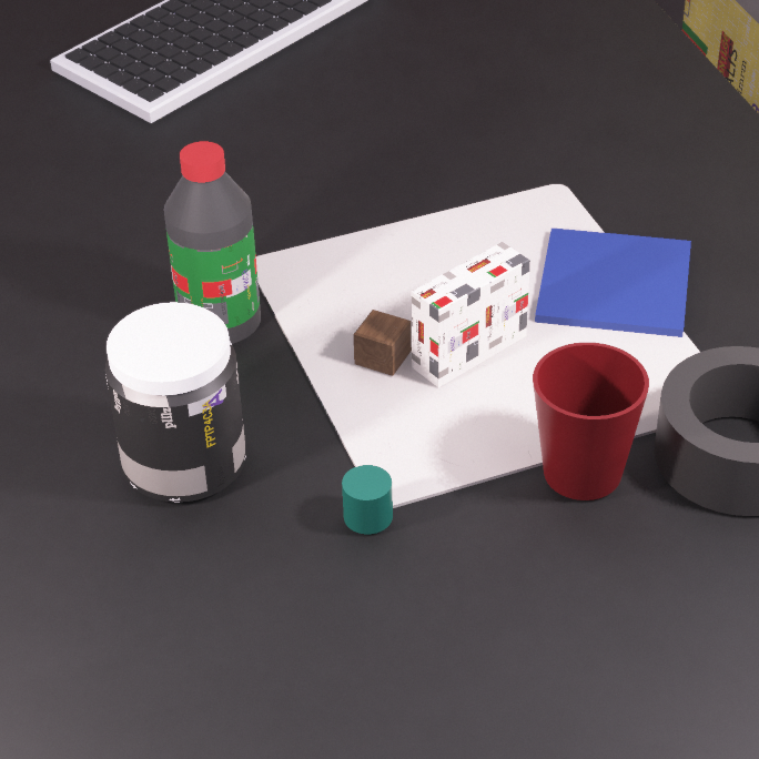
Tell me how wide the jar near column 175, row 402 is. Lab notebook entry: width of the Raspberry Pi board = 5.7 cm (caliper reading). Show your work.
Distance ≈ 106.9 cm
Edges: (113, 409), (239, 395)
Size in the image = √((239 − 113)² + (409 − 395)²) = 127 px
Focal length ≈ 1690 px
Real size = distance × size in the image ÷ focal length = 106.9 × 127 ÷ 1690 = 8.0 cm
